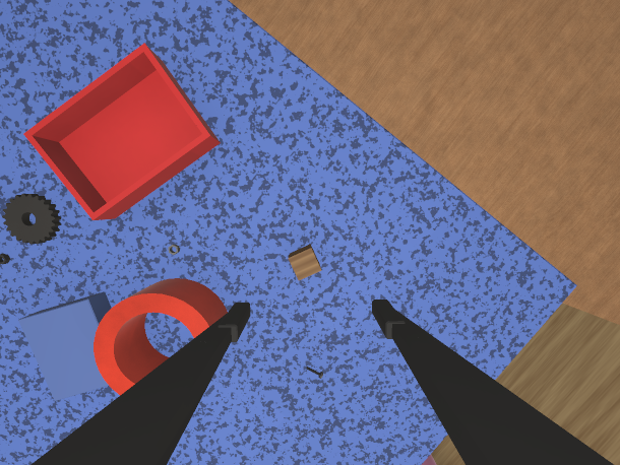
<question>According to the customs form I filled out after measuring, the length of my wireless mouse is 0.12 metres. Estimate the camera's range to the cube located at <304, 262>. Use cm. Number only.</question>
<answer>25.9</answer>
